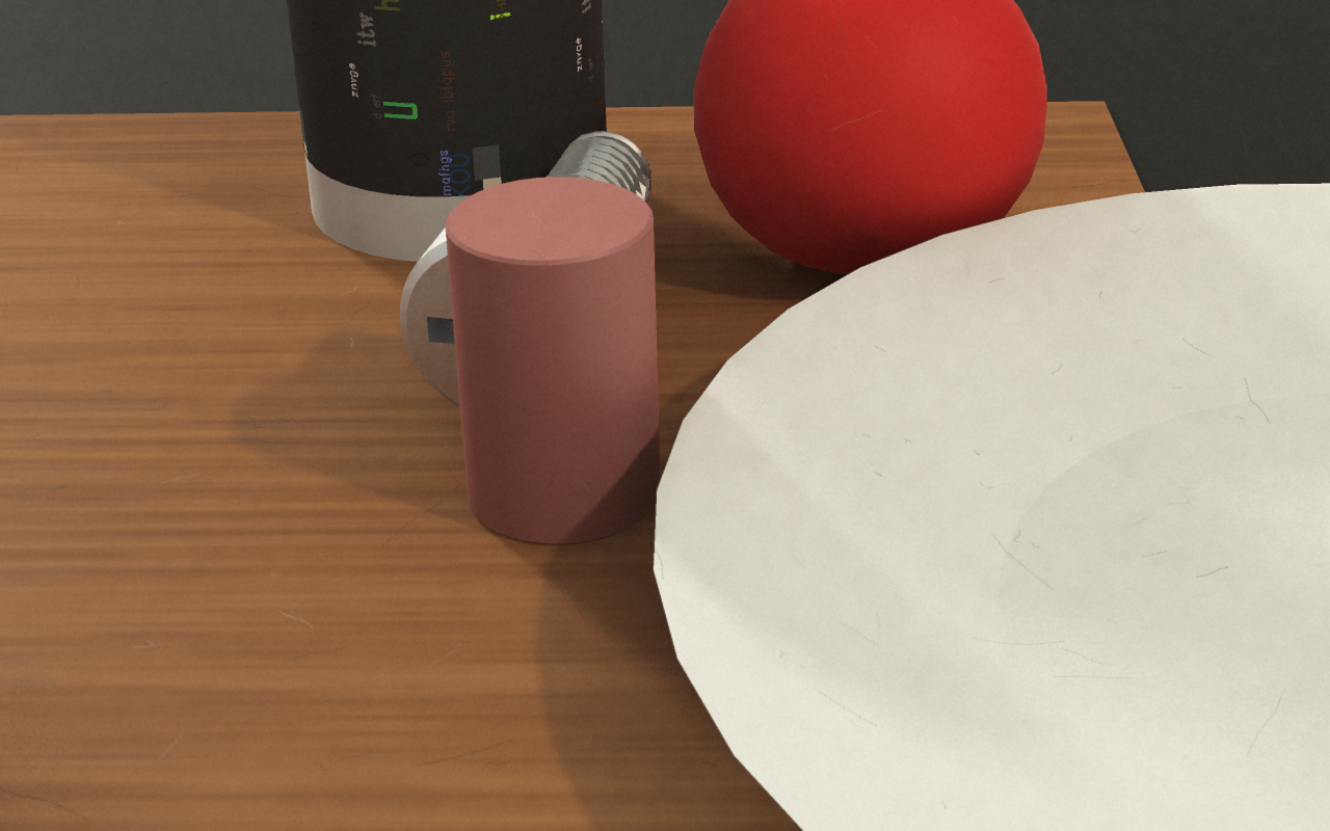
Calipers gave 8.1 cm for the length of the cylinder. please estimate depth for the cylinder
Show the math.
Real size = 8.1 cm, as given
Edges: (547, 178), (561, 543)
Apparent size = √((561 − 547)² + (543 − 178)²) = 365 px
Focal length ≈ 2060 px
Distance = focal length × real size ÷ apparent size = 2060 × 8.1 ÷ 365 = 45.7 cm
